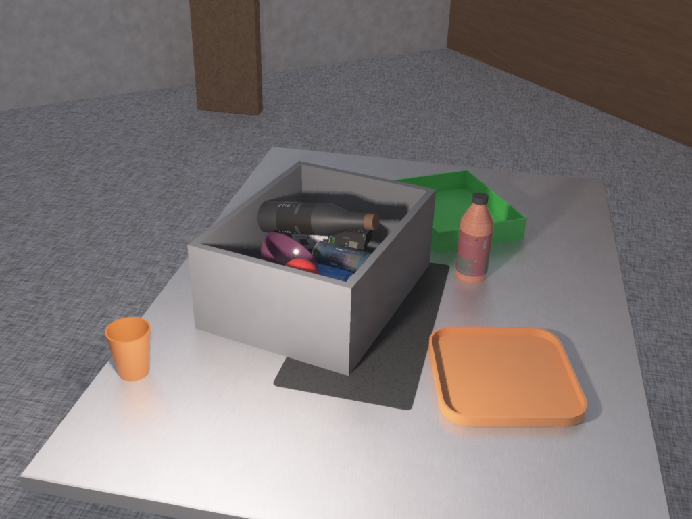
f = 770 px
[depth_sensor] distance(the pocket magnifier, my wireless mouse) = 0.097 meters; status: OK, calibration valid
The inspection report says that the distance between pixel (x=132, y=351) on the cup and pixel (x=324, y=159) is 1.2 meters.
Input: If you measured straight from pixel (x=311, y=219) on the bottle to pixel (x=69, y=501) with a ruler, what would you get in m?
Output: 1.3 meters
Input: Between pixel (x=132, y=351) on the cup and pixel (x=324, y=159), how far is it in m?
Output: 1.2 meters
